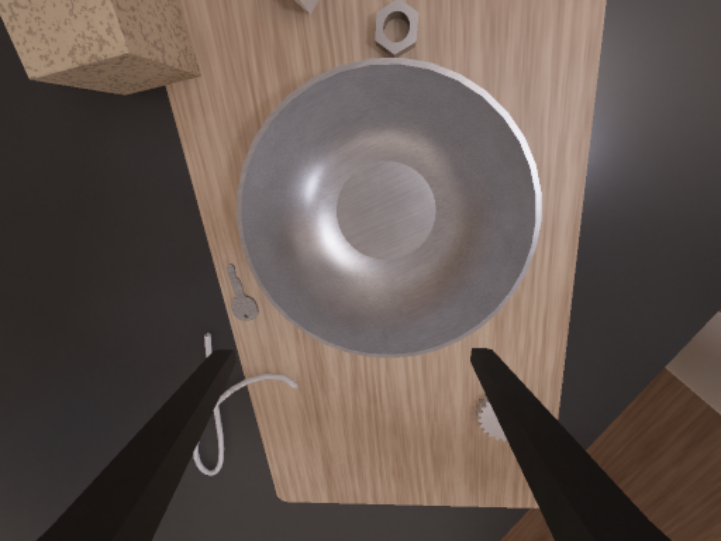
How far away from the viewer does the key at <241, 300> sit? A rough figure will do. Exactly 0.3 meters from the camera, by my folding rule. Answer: 0.3 meters
